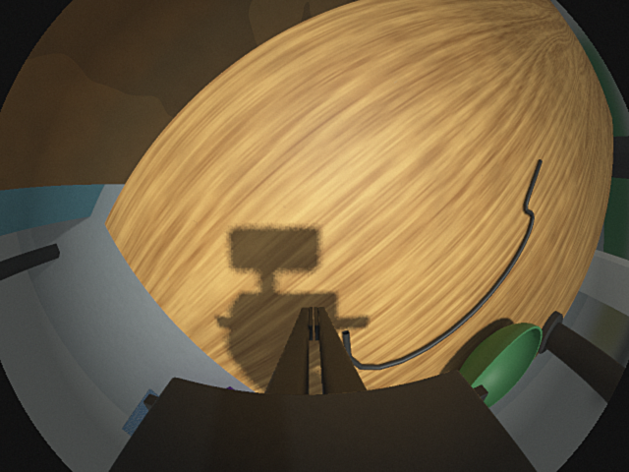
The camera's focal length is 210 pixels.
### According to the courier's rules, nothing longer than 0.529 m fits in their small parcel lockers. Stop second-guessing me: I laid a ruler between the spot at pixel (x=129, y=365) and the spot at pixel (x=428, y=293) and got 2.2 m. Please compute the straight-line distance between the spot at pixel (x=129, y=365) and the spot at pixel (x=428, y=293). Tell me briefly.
The distance from the spot at pixel (x=129, y=365) to the spot at pixel (x=428, y=293) is 2.2 m.

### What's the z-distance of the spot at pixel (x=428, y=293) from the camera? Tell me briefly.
The camera sees the spot at pixel (x=428, y=293) at a depth of 0.141 m.

